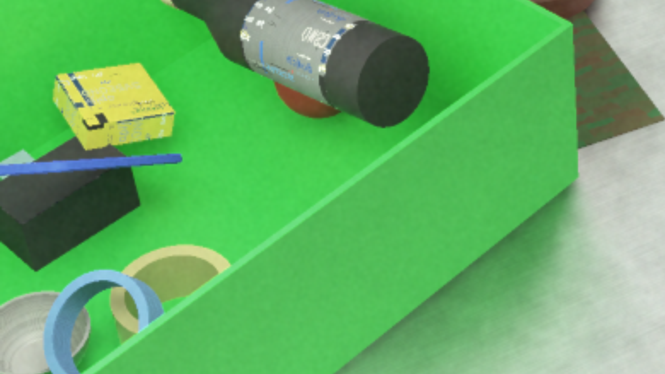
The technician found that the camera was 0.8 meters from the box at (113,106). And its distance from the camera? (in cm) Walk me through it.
Depth ~ 80.0 cm, as given
Answer: 80.0 cm
